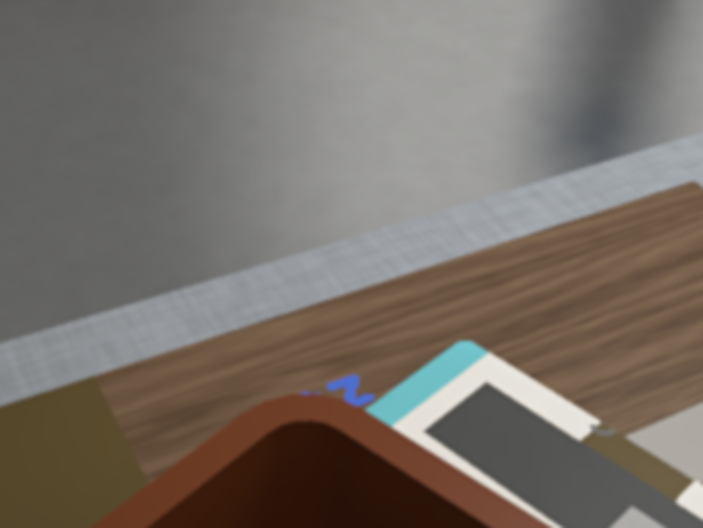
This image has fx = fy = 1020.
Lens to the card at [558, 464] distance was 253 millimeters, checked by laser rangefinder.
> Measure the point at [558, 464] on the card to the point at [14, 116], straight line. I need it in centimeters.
186 centimeters
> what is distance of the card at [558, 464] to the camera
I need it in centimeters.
25.3 centimeters
